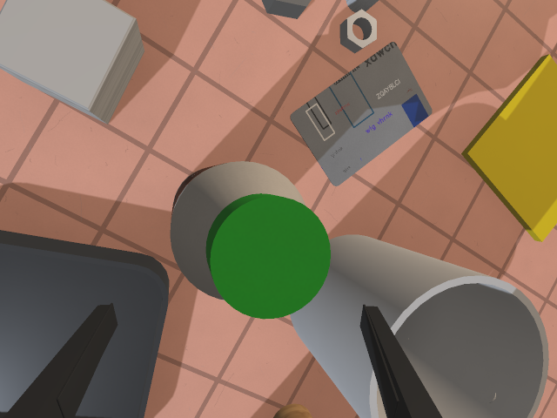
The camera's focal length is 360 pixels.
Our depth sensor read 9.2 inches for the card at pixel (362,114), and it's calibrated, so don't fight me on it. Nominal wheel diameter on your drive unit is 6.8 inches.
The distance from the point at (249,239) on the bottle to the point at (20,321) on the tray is 6.9 inches.
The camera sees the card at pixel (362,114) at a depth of 9.2 inches.
